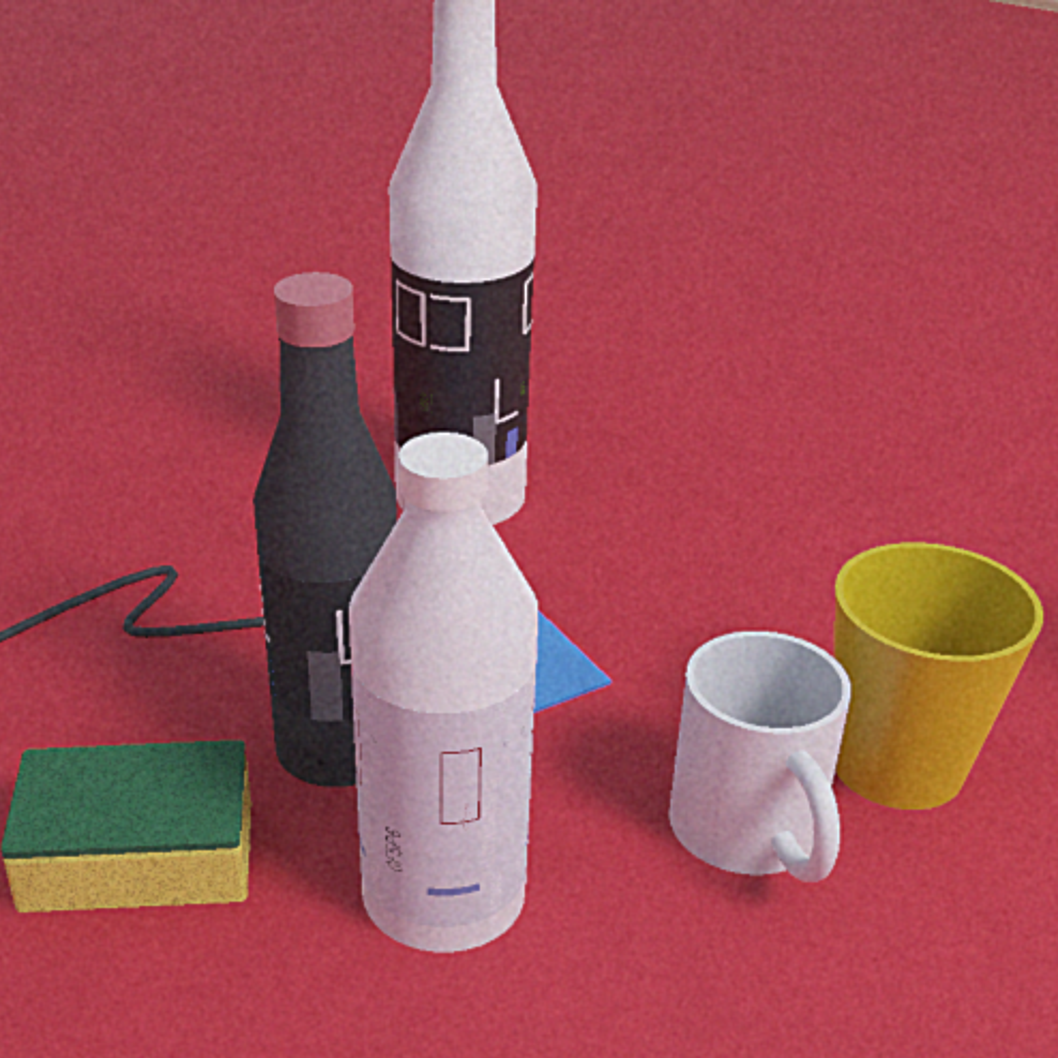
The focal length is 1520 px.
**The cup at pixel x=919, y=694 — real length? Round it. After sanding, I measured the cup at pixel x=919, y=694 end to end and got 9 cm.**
9 cm

